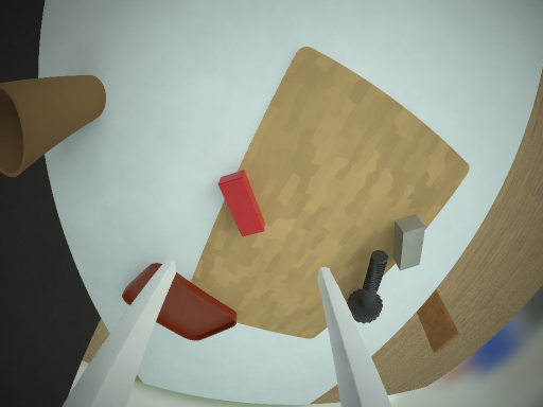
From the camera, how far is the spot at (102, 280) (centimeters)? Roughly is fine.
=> 31 centimeters
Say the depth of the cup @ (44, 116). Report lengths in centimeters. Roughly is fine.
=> 10 centimeters
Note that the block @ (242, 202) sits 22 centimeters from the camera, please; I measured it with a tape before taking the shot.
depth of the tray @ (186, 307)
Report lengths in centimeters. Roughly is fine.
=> 33 centimeters
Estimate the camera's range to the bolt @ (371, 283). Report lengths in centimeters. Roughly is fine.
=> 26 centimeters
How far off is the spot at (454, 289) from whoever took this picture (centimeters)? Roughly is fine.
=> 172 centimeters
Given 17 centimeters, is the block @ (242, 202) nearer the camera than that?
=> no
